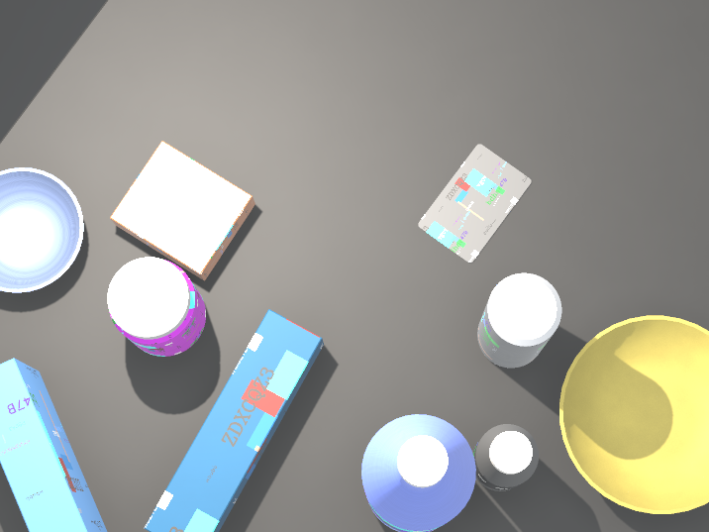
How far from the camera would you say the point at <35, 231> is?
about 124 centimeters
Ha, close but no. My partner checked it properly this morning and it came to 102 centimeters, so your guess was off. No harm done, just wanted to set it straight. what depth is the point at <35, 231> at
102 centimeters
